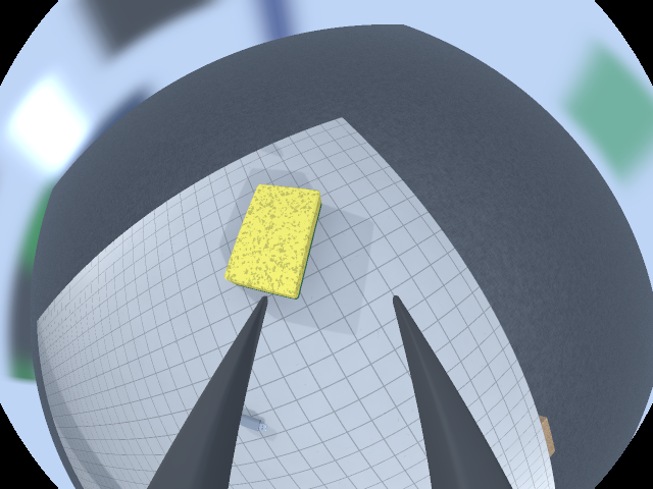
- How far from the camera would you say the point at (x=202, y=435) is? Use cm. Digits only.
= 3.9
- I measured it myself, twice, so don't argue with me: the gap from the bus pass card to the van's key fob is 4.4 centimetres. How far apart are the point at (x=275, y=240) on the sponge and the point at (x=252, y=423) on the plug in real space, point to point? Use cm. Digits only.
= 18.4
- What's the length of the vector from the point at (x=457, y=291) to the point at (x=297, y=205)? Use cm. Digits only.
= 19.1
